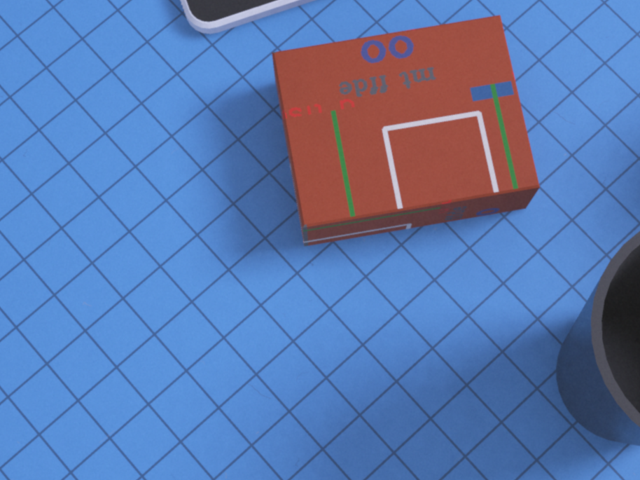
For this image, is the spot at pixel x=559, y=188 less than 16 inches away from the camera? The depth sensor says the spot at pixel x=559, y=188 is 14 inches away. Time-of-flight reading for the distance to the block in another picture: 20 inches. yes
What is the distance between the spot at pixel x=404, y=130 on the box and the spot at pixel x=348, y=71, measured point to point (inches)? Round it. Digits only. 1
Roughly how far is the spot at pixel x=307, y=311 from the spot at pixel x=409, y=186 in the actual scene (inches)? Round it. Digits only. 2
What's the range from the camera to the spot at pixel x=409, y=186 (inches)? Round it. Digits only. 13
